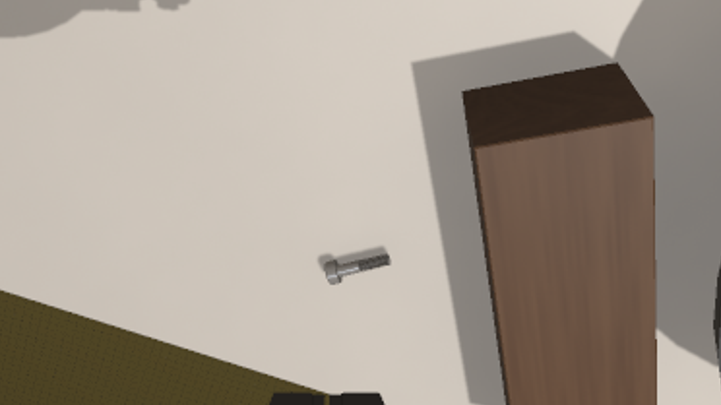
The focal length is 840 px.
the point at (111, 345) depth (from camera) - 135.9 centimeters.
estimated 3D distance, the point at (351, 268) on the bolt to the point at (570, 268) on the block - 7 centimeters.
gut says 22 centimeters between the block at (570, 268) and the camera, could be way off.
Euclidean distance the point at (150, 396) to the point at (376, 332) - 122 centimeters.
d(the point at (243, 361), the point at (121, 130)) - 9.3 centimeters.
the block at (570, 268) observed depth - 22.6 centimeters.
